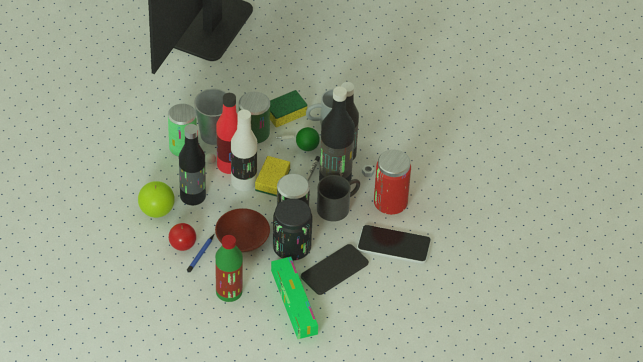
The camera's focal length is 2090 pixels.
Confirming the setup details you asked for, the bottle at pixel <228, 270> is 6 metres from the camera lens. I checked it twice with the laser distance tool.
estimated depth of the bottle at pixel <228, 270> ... 6 metres.
